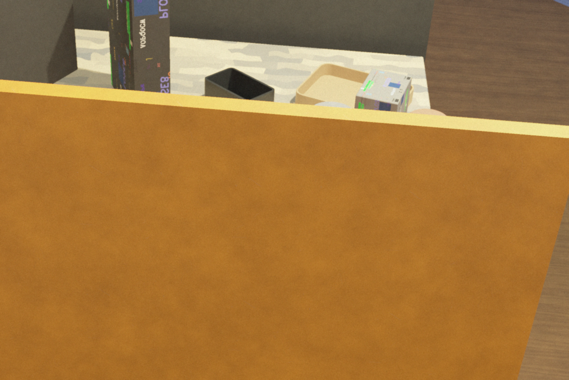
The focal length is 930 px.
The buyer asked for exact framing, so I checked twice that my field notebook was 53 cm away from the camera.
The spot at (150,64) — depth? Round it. 143 cm
